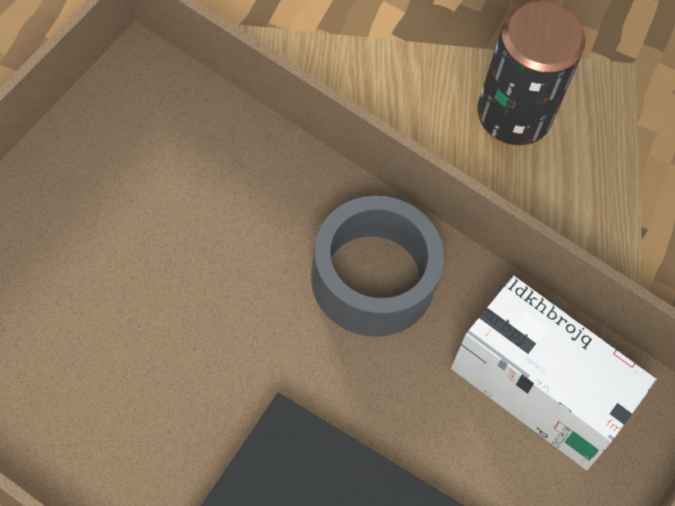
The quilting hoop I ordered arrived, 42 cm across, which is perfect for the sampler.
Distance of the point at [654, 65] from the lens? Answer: 120.5 cm
